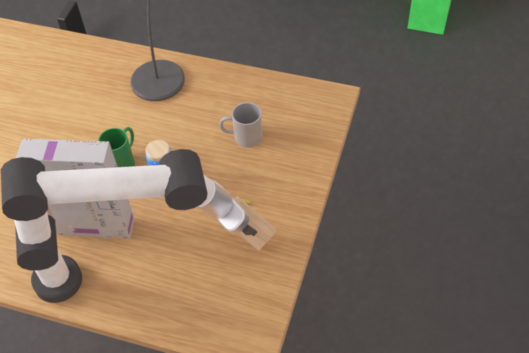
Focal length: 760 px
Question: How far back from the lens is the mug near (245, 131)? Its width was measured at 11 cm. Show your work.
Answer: Real span = 11.0 cm (as stated)
Edges: (232, 111), (261, 139)
Span in pixels = √((261 - 232)² + (139 - 111)²) = 40 px
Distance = focal length · real span / span in pixels = 760 · 11.0 / 40 = 209.0 cm
